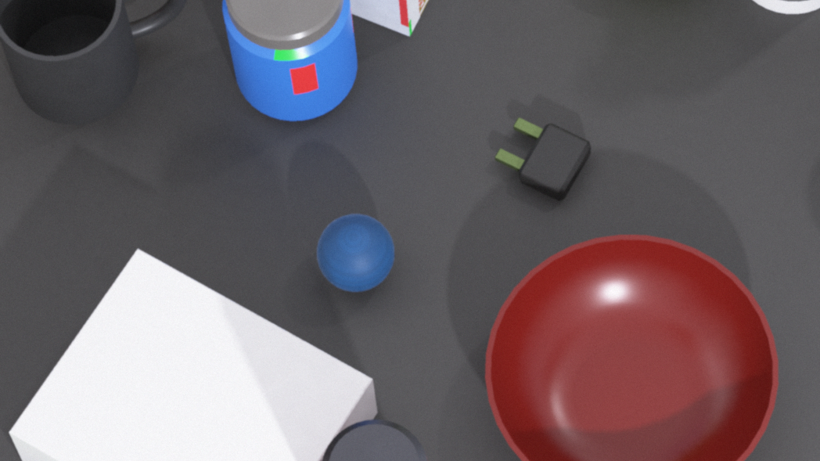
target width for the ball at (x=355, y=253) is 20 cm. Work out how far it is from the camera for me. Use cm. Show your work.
Physical span ≈ 4.2 cm
Edges: (317, 252), (393, 252)
Span in the image = 393 - 317 = 76 px
Focal length ≈ 3000 px
Distance = focal length × physical span / span in the image = 3000 × 4.2 / 76 = 165.8 cm
